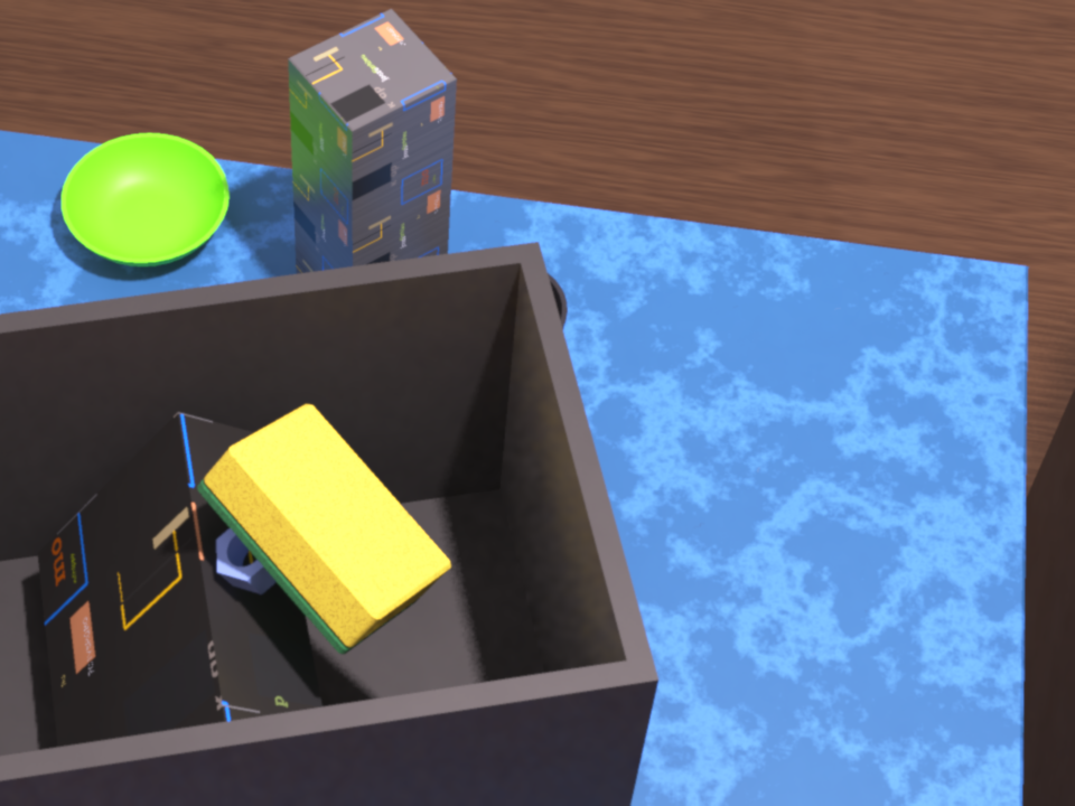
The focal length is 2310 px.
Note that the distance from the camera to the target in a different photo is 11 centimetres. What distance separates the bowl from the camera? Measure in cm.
150 centimetres
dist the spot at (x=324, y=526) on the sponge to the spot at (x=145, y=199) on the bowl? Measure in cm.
44.2 centimetres
